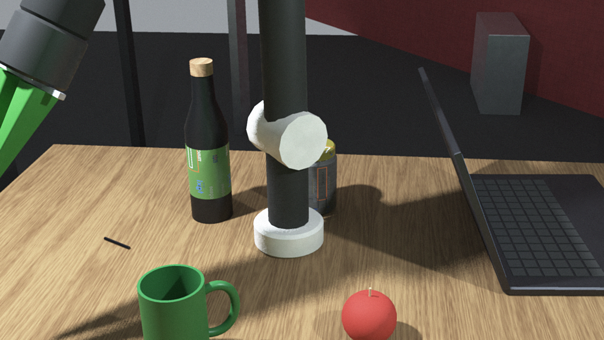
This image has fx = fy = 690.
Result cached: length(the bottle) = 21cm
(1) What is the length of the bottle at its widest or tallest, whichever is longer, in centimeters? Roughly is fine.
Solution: 21cm.
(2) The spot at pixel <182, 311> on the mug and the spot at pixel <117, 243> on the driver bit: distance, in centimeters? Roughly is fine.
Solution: Around 27cm.
